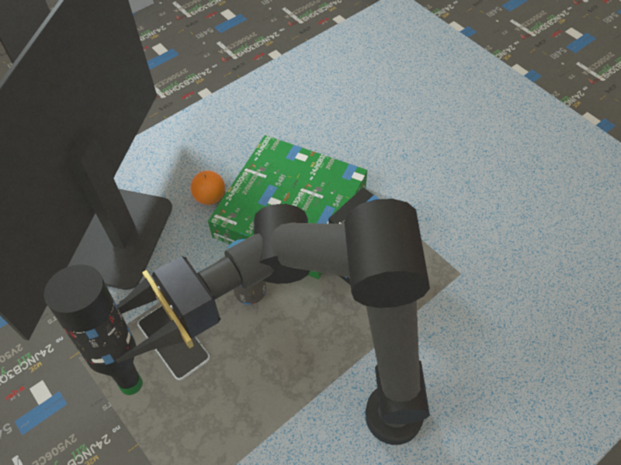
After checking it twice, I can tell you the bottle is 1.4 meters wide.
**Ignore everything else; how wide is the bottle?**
About 0.058 meters, going by the photo. Is 1.4 meters a typo?

